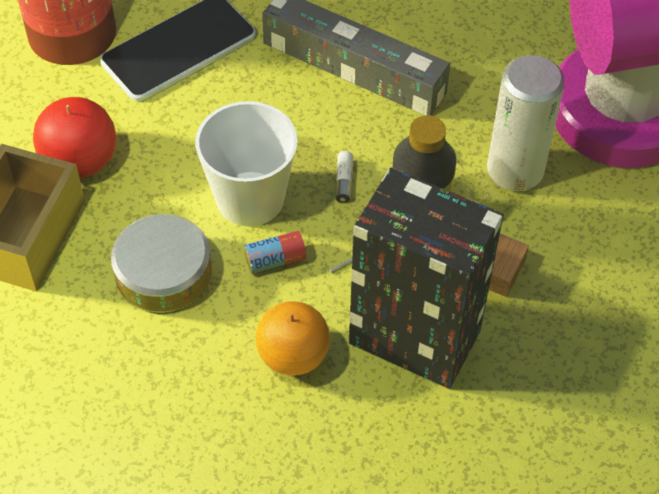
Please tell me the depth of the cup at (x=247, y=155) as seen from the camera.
49 in
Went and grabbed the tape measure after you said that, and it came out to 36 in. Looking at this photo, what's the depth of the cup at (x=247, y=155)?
36 in
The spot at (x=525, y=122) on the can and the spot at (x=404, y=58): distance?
4.8 in
